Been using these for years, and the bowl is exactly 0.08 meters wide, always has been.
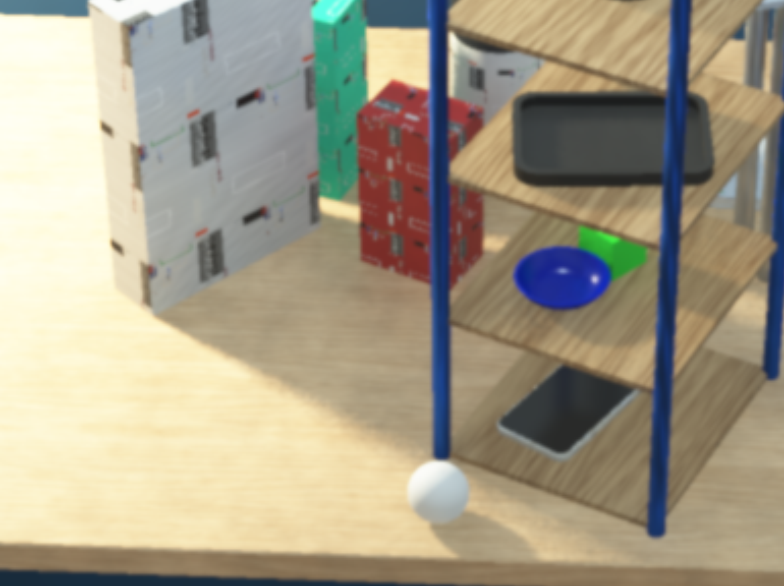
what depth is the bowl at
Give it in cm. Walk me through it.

True span ~ 8.0 cm (given)
Edges: (514, 278), (609, 278)
Span in the image = 609 - 514 = 95 px
Focal length ~ 3060 px
Depth = focal length * true span / span in the image = 3060 * 8.0 / 95 = 257.7 cm
